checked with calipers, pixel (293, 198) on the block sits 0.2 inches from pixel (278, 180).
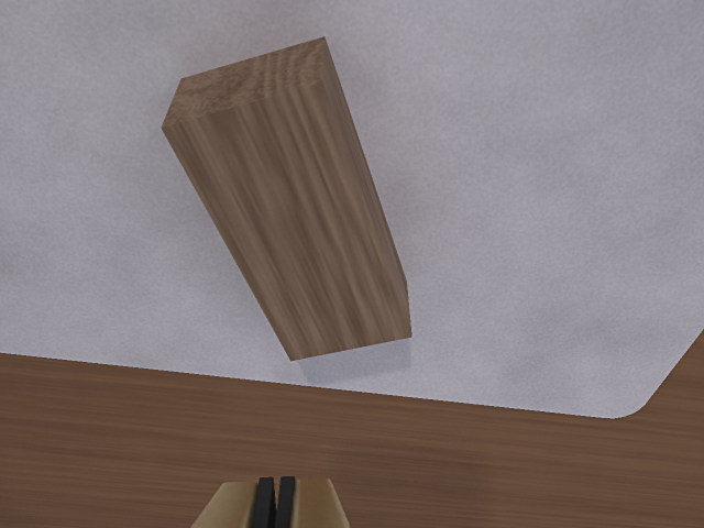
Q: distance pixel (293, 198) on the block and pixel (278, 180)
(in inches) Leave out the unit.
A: 0.2
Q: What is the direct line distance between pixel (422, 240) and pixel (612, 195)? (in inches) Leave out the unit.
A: 1.8
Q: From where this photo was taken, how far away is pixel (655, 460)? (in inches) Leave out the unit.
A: 9.5
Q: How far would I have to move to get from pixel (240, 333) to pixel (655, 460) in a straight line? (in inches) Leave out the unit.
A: 6.2
